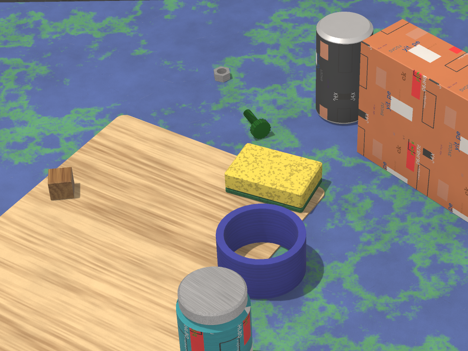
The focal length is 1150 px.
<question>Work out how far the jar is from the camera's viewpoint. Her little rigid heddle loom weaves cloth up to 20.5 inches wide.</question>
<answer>39.3 inches</answer>
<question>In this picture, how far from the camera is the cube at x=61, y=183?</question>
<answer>49.9 inches</answer>
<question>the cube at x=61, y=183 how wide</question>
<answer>1.1 inches</answer>
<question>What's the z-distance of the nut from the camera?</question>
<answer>57.2 inches</answer>
